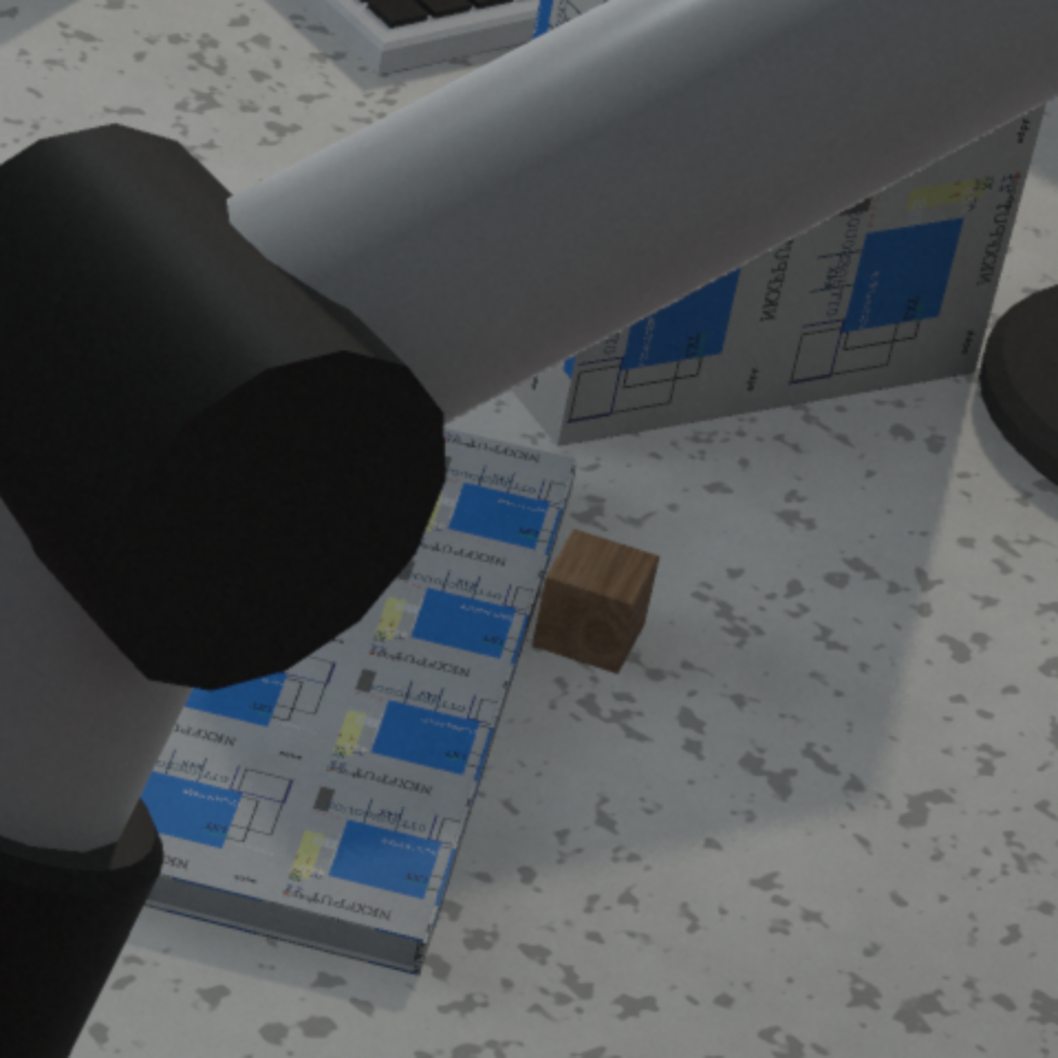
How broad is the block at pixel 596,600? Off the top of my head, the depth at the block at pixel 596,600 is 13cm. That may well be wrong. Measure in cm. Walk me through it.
Depth: about 147.1 cm
Endpoints: (545, 585), (644, 616)
Apparent span = sqrt((644 - 545)^2 + (616 - 585)^2) = 104 px
Focal length: about 4860 px
Real span = depth * apparent span / focal length = 147.1 * 104 / 4860 = 3.1 cm
